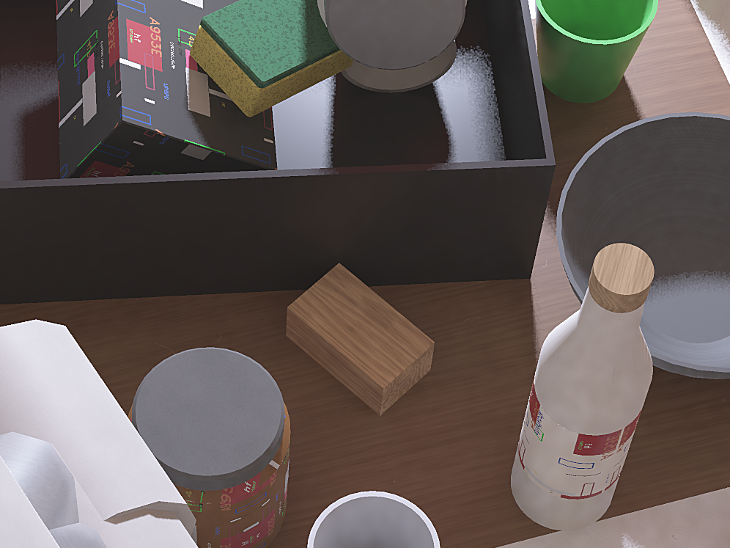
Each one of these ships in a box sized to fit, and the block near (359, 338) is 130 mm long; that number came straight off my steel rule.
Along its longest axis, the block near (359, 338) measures 130 mm.
